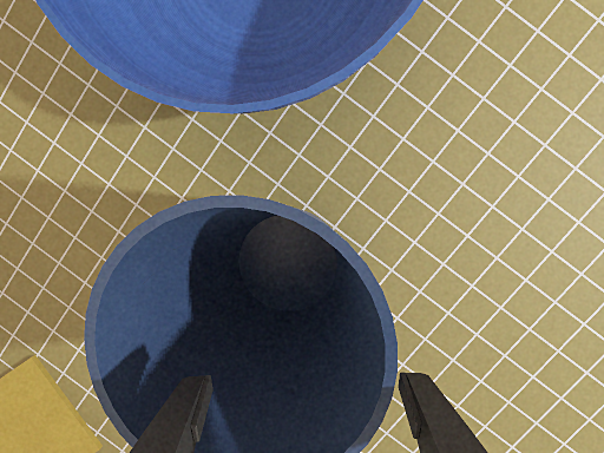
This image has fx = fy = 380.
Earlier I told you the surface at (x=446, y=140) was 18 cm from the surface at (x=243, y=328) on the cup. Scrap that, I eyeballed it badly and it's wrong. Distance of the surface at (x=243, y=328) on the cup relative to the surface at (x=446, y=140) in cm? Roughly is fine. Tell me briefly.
roughly 13 cm
